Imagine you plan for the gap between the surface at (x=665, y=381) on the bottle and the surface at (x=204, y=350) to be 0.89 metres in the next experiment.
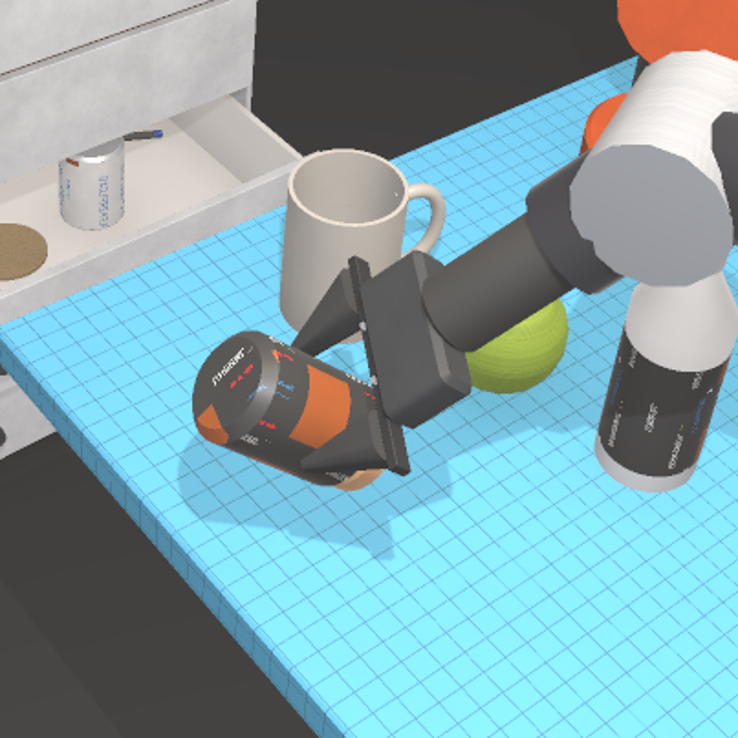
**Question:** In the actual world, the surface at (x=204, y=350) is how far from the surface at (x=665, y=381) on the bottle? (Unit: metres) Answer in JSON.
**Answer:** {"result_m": 0.307}

